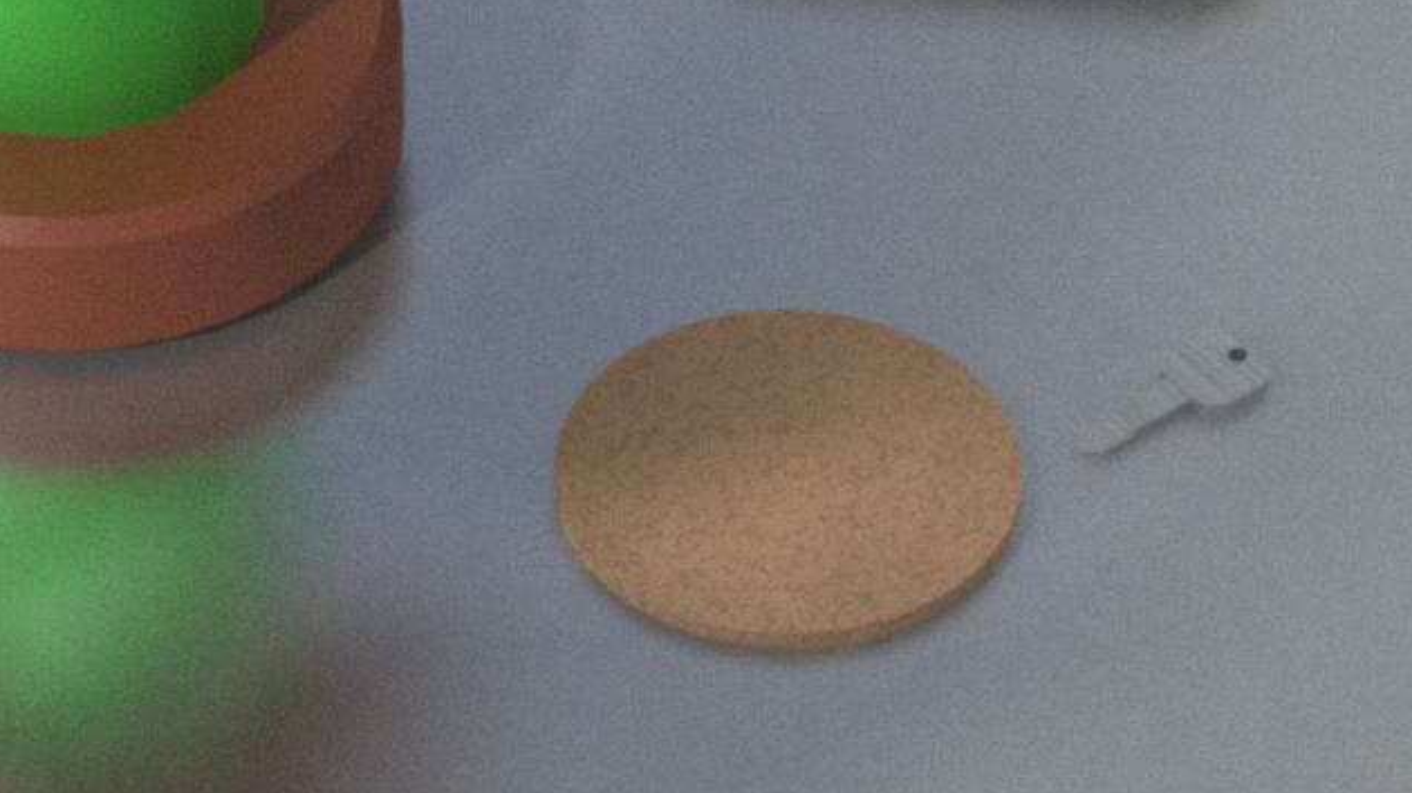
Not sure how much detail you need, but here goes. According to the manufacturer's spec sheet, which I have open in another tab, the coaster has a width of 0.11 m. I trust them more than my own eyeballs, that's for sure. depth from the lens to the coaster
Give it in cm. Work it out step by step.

Physical span ≈ 11.0 cm (given)
Opposite edges: (554, 479), (1020, 479)
Span in the image = 1020 − 554 = 466 px
Focal length ≈ 8280 px
Distance from the camera = focal length × physical span / span in the image = 8280 × 11.0 / 466 = 195.5 cm
